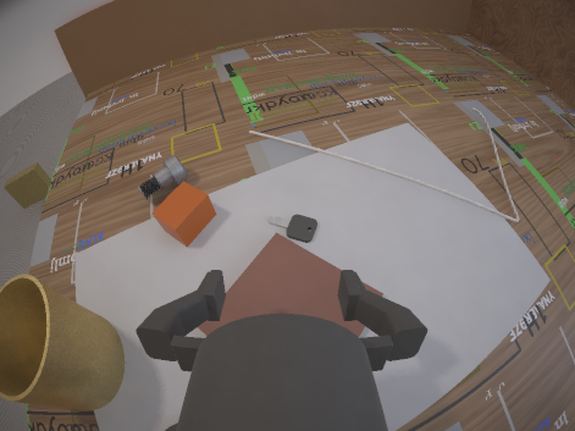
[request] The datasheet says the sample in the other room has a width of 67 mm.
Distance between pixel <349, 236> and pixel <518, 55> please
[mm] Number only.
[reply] 826
